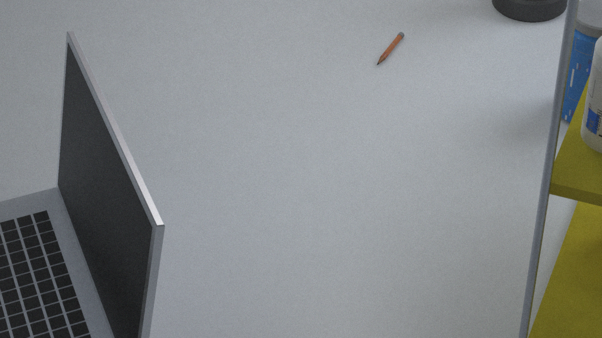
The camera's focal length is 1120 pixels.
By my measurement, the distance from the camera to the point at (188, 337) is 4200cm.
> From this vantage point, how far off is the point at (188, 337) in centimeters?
It looks closer to 115.7cm, so I'd double-check that 4200cm.
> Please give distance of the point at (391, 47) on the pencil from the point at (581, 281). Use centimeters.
Approximately 49.7cm
